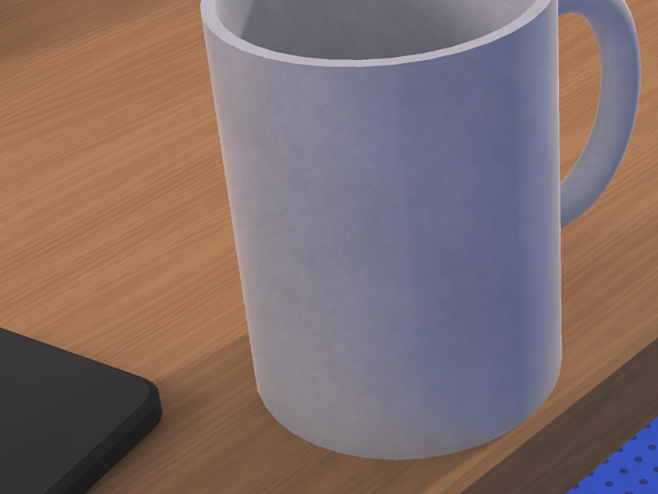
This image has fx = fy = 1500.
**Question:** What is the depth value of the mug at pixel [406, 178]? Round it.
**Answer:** 30 cm

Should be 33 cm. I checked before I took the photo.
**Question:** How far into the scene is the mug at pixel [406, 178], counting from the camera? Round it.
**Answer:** 33 cm

